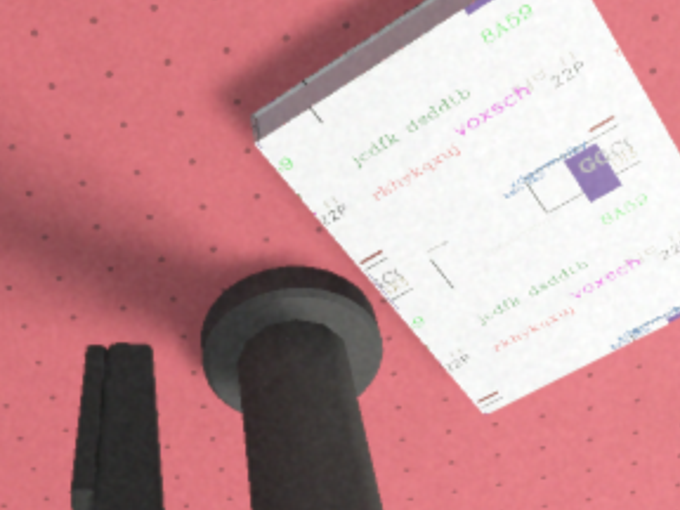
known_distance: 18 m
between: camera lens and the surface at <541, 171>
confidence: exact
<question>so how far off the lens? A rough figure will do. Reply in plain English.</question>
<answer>That 18 m doesn't fit this picture. I'd estimate 18 inches.</answer>
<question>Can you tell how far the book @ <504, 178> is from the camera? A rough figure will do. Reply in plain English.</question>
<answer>Close to 18 inches.</answer>
